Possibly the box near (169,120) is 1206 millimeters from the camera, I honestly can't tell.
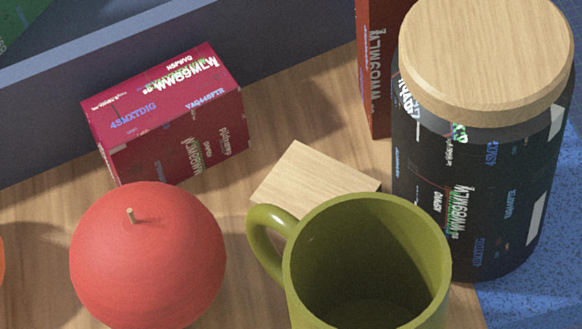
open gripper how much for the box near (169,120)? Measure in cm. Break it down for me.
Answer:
Depth ≈ 54.2 cm
Edge pixels: (102, 155), (240, 89)
Apparent size = √((240 − 102)² + (155 − 89)²) = 153 px
Focal length ≈ 1080 px
True size = depth × apparent size / focal length = 54.2 × 153 / 1080 = 7.7 cm
